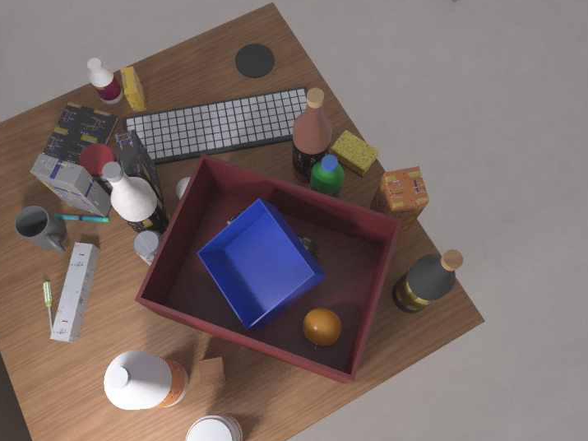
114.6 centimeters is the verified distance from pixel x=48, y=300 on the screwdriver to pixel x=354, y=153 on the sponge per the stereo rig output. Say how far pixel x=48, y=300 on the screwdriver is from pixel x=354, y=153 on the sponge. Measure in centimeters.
114.6 centimeters
